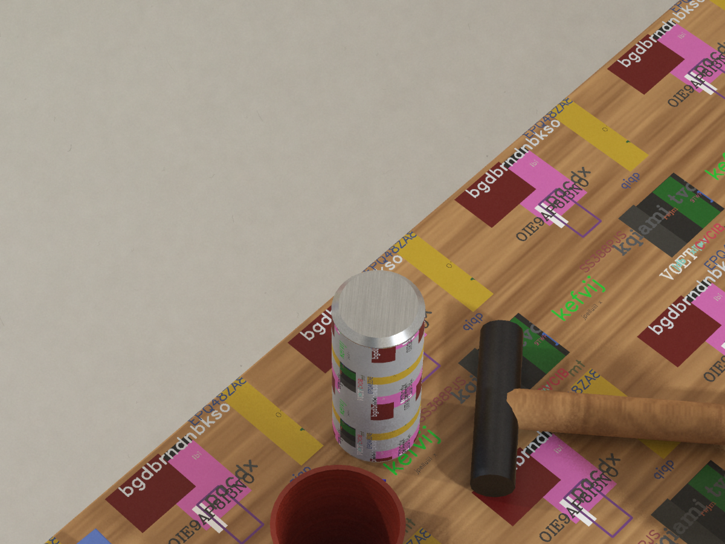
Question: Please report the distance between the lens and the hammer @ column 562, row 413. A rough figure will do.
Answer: roughly 4 feet

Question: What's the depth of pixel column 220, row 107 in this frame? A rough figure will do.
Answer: roughly 9 feet

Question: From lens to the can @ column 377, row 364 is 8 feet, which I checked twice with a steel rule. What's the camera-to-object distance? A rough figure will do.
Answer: 8 feet

